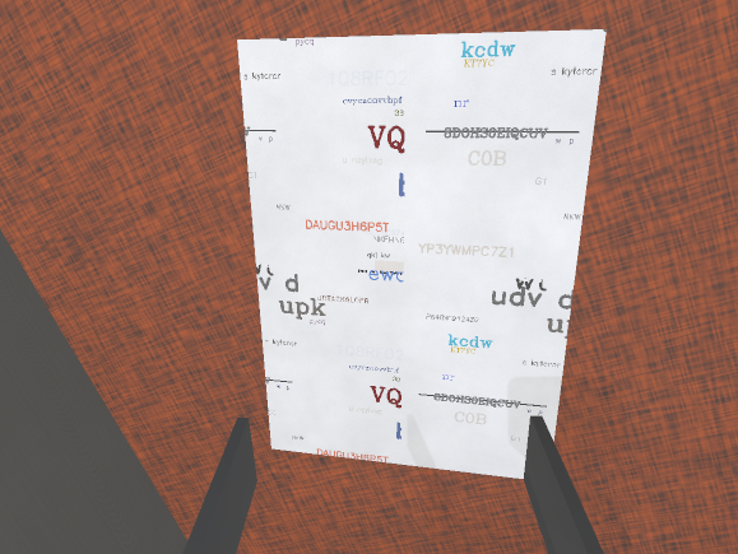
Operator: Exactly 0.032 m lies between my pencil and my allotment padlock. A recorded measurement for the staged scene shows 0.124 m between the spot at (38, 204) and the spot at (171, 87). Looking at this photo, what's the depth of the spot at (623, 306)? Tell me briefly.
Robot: That's 0.285 m.
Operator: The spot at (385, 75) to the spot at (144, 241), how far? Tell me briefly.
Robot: Straight line: 0.18 m.
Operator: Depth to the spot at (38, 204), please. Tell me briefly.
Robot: The camera is 0.333 m from the spot at (38, 204).
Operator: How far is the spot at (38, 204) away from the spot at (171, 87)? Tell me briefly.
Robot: It comes to 0.124 m.
